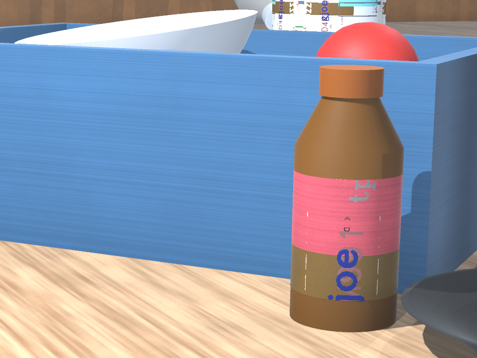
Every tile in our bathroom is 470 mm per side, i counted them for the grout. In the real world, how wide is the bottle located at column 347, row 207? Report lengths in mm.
about 50 mm
